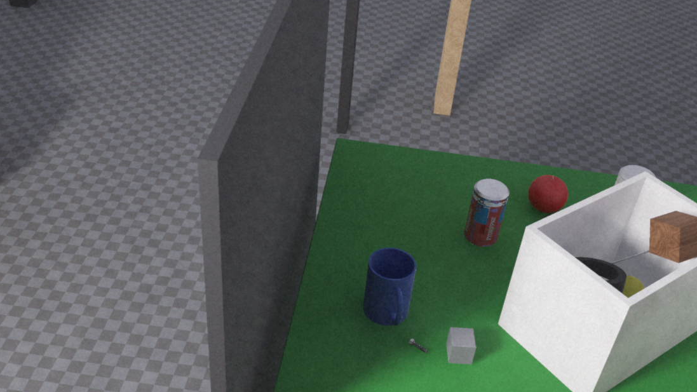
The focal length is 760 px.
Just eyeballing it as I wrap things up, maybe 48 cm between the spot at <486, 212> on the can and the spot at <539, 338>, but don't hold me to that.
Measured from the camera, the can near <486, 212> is 140.9 cm away.
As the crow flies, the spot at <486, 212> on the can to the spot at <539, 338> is 27.8 cm.
